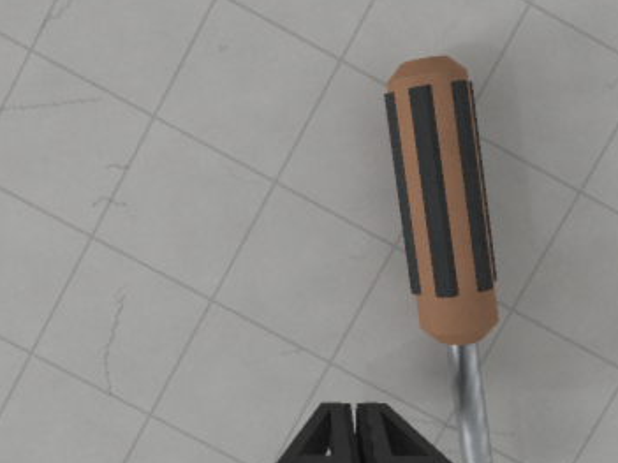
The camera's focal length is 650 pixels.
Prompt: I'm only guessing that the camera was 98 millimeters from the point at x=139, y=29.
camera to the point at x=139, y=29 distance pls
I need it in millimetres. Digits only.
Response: 125

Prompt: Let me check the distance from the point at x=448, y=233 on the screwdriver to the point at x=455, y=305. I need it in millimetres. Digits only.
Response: 13

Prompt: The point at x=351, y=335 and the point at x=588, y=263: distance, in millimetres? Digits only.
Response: 50

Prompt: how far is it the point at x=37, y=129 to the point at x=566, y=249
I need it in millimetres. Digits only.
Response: 107

